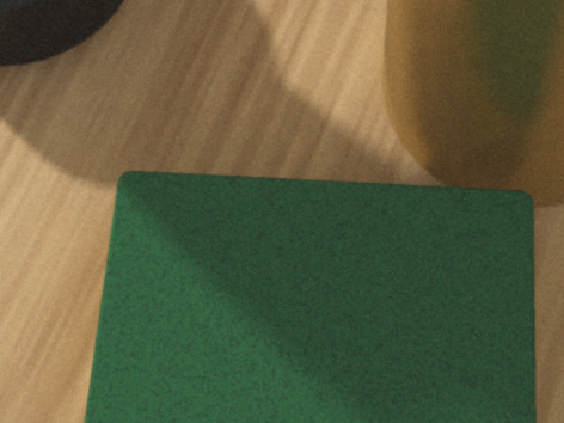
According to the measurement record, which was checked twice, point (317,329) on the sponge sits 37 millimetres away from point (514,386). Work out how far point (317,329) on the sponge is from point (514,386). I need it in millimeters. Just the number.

37

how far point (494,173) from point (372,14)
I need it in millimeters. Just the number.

55

